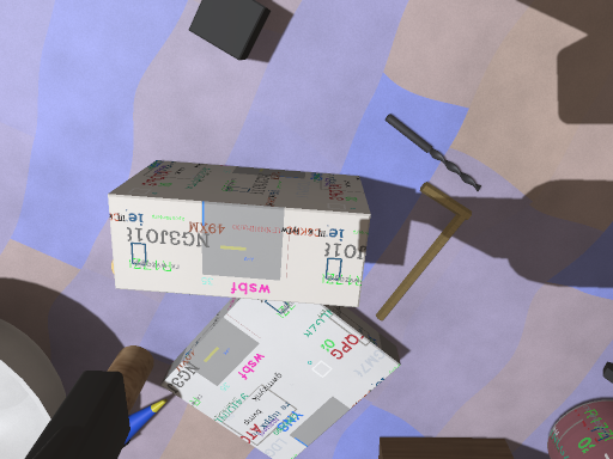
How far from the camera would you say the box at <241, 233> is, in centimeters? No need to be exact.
20 cm
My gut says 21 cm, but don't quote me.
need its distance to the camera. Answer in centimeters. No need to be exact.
20 cm
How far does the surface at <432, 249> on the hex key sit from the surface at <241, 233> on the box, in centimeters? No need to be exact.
12 cm
